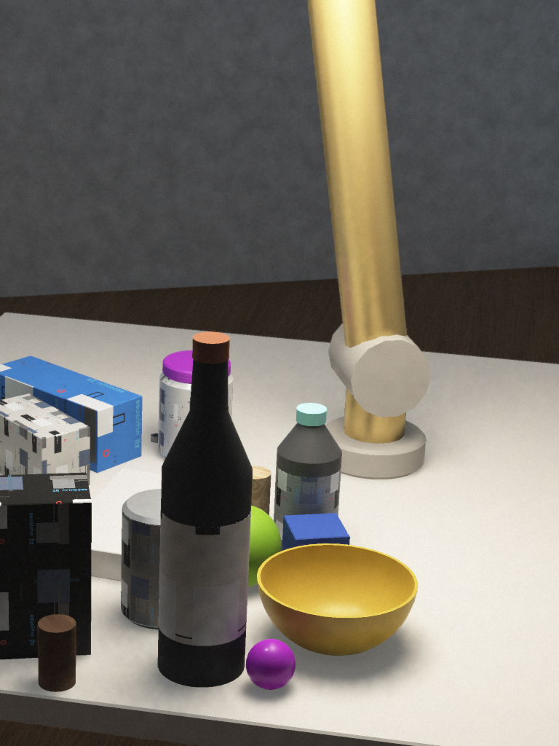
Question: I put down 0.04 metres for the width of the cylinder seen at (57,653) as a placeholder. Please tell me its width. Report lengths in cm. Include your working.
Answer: Depth ≈ 134.5 cm
Edges: (38, 653), (75, 653)
Size in pixels = 75 - 38 = 37 px
Focal length ≈ 1610 px
Real size = depth · size in pixels / focal length = 134.5 · 37 / 1610 = 3.1 cm
